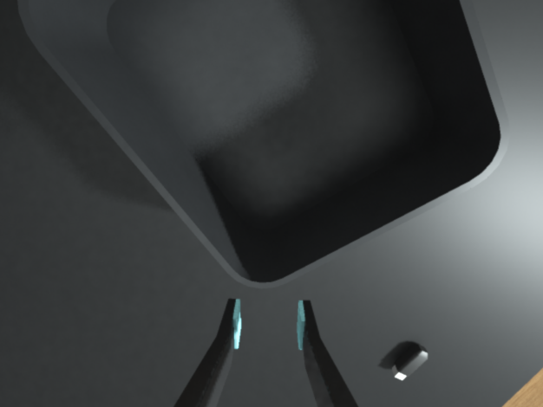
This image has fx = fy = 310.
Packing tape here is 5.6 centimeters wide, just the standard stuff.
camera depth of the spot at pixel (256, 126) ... 27 centimeters
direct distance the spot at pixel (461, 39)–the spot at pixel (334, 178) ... 14.3 centimeters
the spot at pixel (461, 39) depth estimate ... 17.7 centimeters
